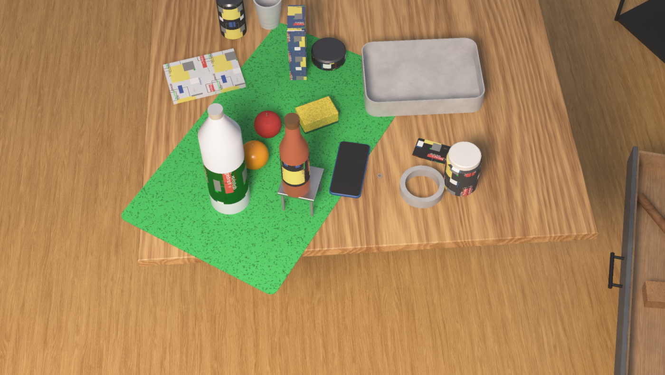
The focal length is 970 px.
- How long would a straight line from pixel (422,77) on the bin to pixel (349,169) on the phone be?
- approximately 0.33 m
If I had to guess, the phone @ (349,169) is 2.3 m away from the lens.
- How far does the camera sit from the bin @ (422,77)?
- approximately 2.35 m
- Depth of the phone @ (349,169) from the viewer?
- approximately 2.19 m
